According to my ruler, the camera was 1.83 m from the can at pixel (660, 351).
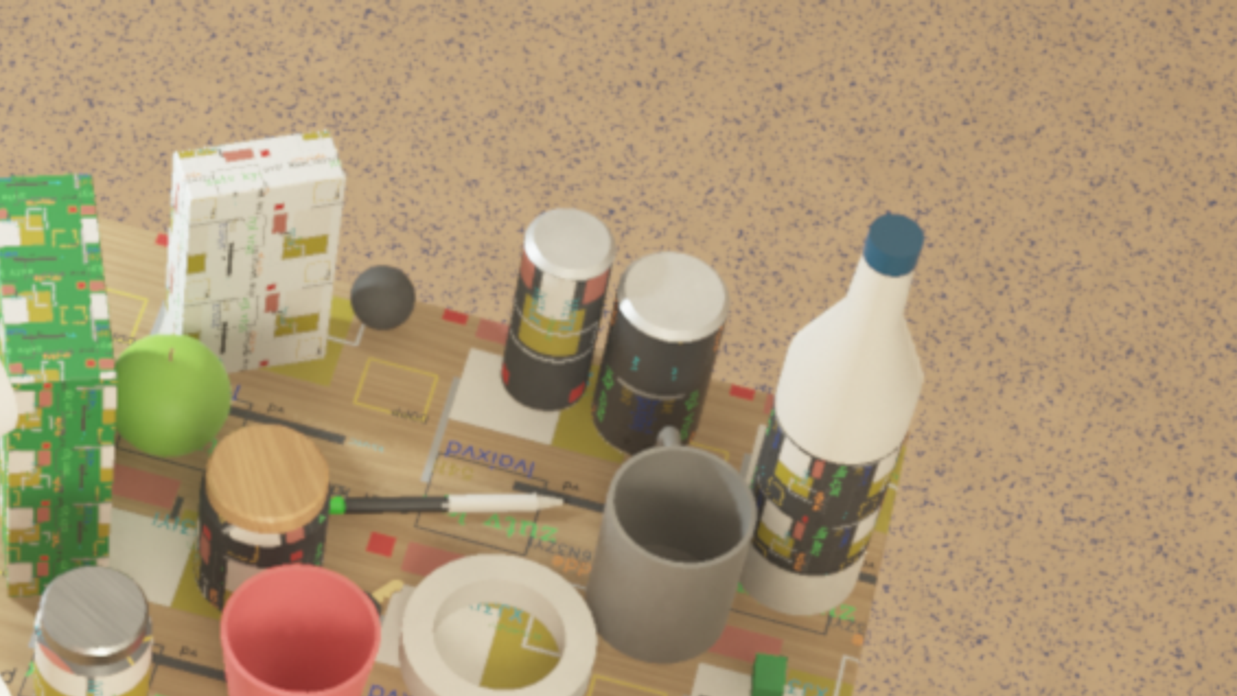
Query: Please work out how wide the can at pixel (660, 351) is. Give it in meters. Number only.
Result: 0.06
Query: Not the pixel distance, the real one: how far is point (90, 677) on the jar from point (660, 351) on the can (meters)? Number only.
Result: 0.35
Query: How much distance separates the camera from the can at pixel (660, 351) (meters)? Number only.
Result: 1.83
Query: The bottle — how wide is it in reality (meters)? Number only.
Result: 0.07
